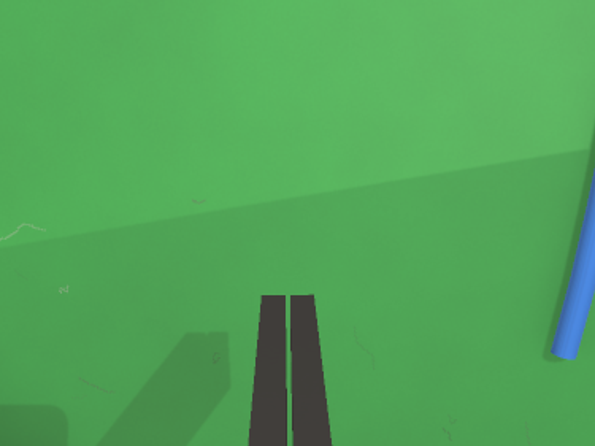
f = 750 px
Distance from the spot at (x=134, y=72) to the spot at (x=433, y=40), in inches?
About 3.1 in apart.

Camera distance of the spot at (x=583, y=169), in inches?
Somewhere near 7.9 in.

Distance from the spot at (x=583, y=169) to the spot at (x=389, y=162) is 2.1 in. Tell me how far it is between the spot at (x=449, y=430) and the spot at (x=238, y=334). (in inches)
2.8 in

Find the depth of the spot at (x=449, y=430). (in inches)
That's 8.9 in.

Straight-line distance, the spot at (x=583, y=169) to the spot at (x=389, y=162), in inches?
It's 2.1 in, as stated.

